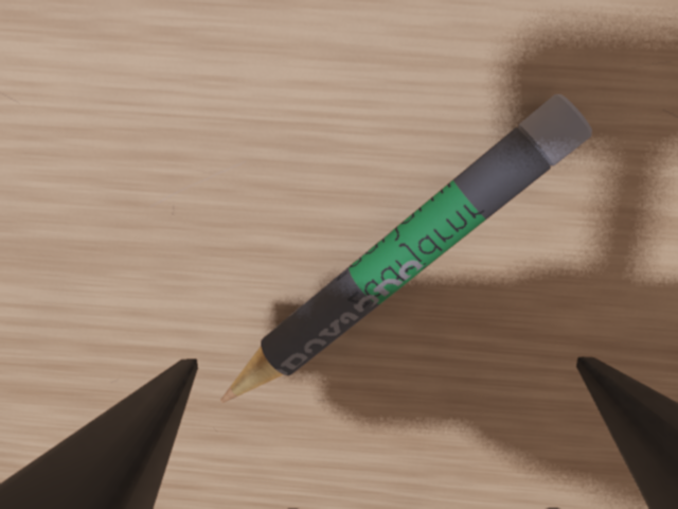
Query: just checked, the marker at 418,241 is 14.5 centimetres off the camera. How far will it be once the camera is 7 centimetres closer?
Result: That comes to 7.5 centimetres.
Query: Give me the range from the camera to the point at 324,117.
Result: That's 14.8 centimetres.
